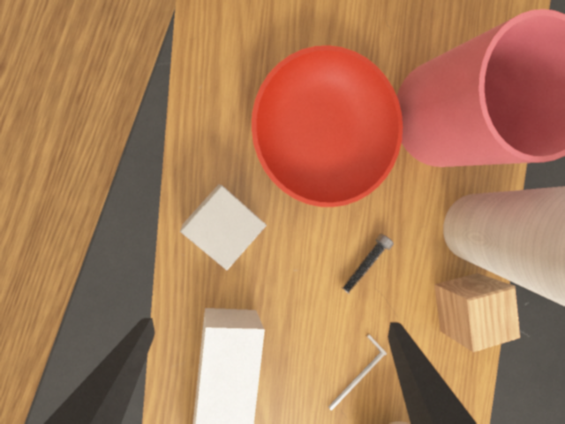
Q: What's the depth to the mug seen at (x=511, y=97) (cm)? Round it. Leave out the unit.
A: 26
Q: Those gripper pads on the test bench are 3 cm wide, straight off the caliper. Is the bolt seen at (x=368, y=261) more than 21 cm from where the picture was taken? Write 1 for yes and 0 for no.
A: 1
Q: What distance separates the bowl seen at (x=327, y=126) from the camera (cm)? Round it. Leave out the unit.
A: 26
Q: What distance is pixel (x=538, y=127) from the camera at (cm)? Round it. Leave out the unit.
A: 24
